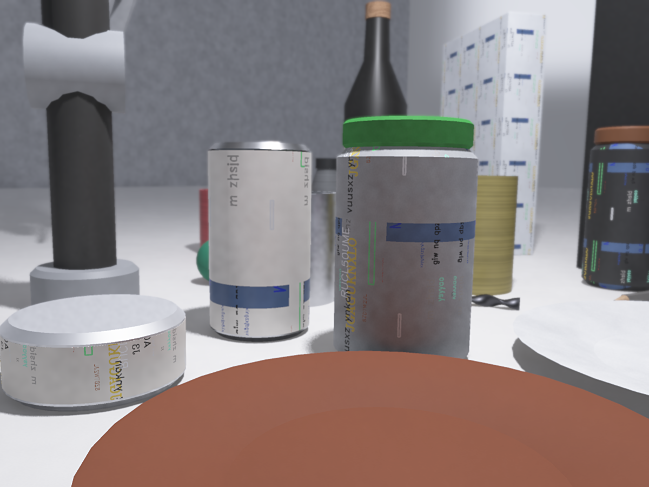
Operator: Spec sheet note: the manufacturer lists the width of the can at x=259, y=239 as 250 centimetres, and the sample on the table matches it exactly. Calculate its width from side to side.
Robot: That 250 centimetres doesn't fit this picture. I'd estimate 6.3 centimetres.
